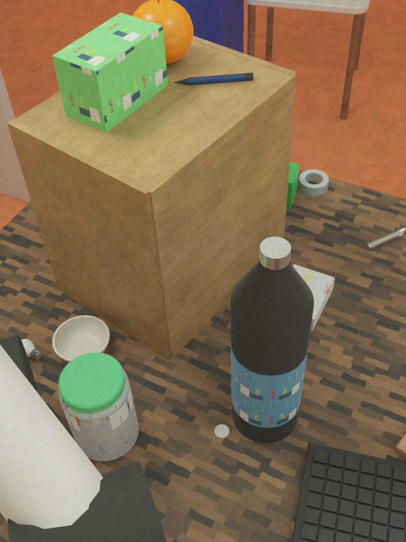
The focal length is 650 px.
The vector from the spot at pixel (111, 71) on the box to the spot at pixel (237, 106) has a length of 16.2 centimetres.
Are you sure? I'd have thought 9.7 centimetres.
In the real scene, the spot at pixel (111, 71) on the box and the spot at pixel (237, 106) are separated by 16.2 centimetres, point to point.
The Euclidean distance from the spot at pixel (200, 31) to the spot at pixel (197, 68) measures 147.6 centimetres.
